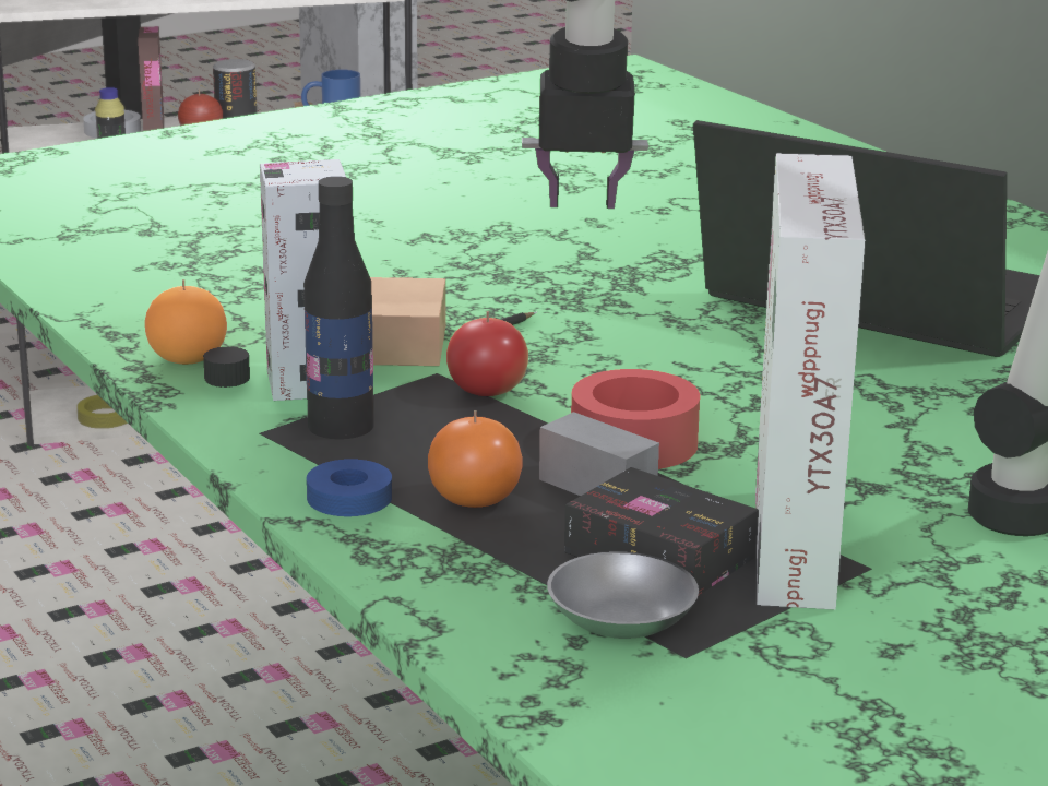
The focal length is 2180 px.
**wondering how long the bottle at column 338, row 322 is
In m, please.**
Looks like 0.24 metres.

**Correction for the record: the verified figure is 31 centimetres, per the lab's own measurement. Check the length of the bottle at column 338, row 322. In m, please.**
It's 0.31 metres long.

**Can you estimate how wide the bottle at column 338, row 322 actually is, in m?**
0.08 metres wide.

